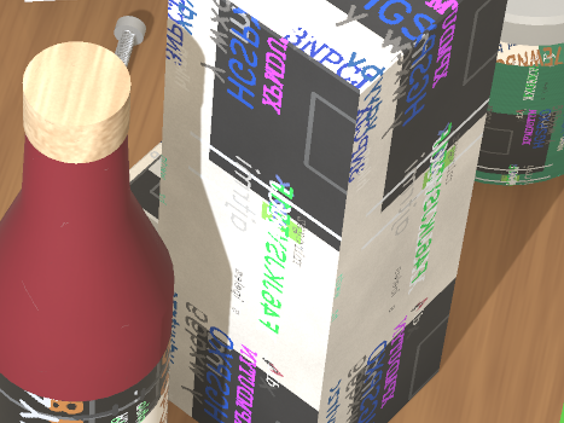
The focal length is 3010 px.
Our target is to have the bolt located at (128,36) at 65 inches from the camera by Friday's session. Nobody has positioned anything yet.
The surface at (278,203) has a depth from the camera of 36 inches.
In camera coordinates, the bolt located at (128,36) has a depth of 44.7 inches.
